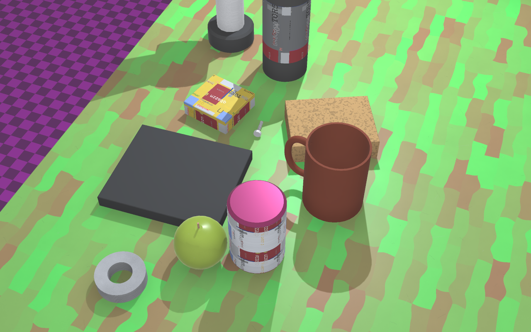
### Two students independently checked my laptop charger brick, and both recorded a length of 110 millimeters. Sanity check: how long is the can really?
125 millimeters.

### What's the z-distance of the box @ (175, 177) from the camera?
976 millimeters.

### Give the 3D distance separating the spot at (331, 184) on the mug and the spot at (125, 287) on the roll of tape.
294 millimeters.

